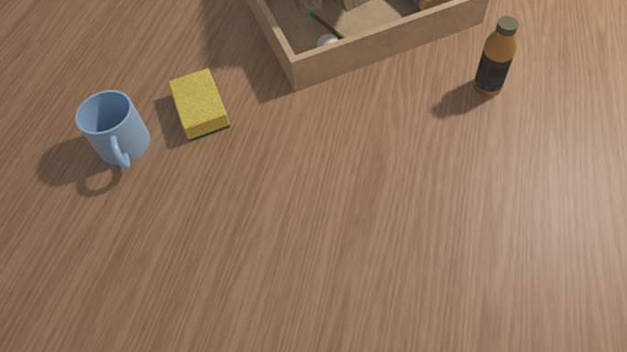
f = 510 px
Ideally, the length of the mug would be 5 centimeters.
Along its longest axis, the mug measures 11 centimeters.
